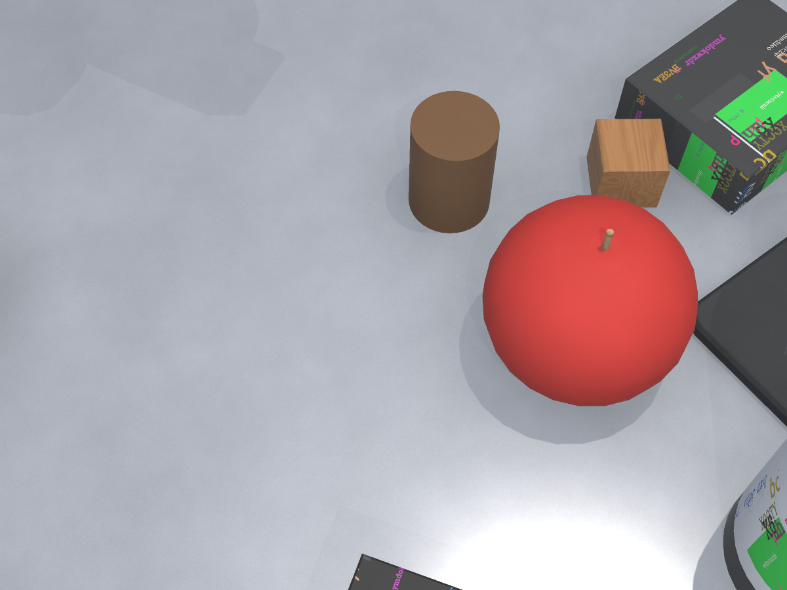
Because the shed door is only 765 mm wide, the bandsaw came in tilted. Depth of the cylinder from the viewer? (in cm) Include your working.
Actual size ≈ 3.5 cm
Edges: (409, 161), (494, 163)
Size in the image = √((494 - 409)² + (163 - 161)²) = 85 px
Focal length ≈ 1080 px
Distance from the camera = focal length × actual size / size in the image = 1080 × 3.5 / 85 = 44.5 cm
